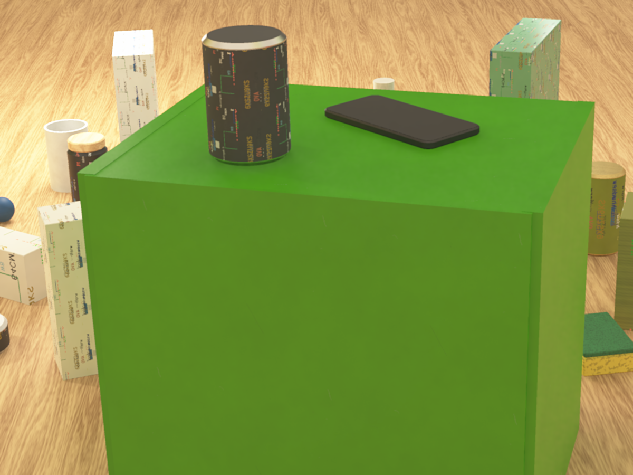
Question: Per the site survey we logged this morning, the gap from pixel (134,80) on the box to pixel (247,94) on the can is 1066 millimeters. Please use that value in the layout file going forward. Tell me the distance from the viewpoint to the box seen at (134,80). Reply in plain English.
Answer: The box seen at (134,80) sits 2189 millimeters from the camera.

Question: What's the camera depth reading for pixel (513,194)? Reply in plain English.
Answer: In camera coordinates, pixel (513,194) has a depth of 1101 millimeters.

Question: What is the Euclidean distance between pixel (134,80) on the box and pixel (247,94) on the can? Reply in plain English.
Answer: A straight line from pixel (134,80) on the box to pixel (247,94) on the can would be 1066 millimeters long.

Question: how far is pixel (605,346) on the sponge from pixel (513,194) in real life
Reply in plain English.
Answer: In the real scene, pixel (605,346) on the sponge and pixel (513,194) are separated by 535 millimeters, point to point.

